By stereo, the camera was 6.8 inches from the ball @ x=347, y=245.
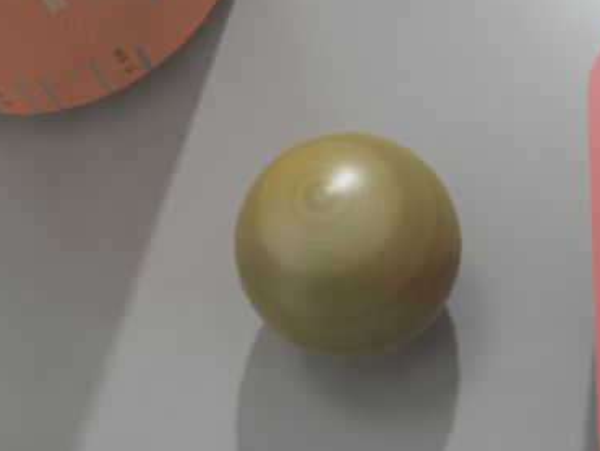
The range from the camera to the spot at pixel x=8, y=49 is 8.2 inches.
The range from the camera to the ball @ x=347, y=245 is 6.8 inches.
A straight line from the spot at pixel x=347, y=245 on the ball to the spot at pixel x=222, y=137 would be 2.2 inches long.
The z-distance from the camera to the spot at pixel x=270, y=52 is 8.9 inches.
